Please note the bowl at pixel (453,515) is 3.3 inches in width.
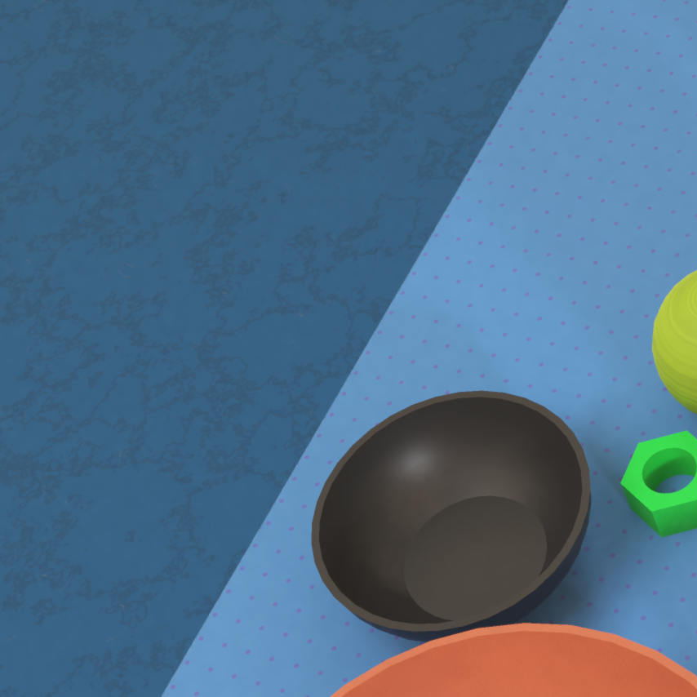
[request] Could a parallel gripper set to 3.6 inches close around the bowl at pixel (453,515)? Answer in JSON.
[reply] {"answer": true}
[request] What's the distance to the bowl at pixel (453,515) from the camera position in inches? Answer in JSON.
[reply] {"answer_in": 26.3}
